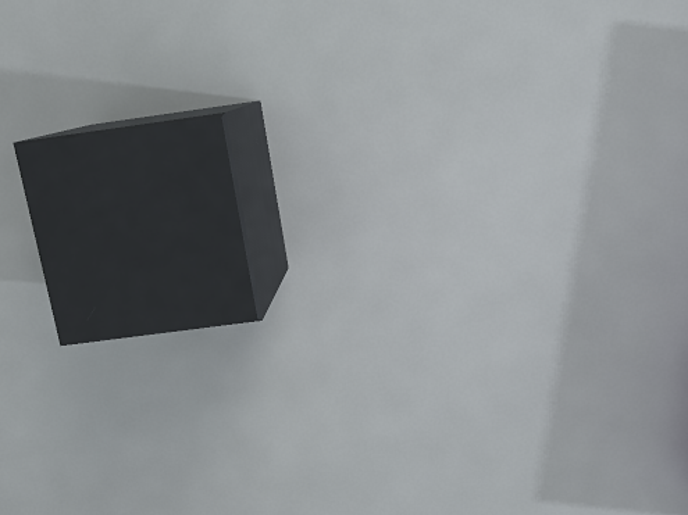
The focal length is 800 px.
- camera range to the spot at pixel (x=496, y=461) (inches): 9
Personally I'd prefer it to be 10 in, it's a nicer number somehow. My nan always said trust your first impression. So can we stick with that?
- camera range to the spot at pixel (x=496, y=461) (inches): 9
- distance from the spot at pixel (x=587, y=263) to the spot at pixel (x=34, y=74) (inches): 6
